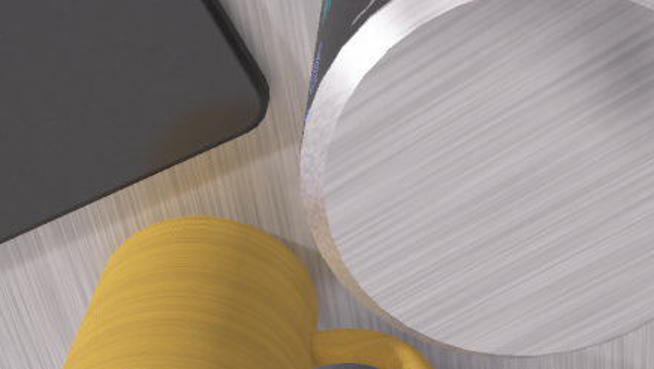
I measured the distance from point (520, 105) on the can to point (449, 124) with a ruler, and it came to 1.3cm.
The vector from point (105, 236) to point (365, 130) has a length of 19.5cm.
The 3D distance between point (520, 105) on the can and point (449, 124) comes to 1.3cm.
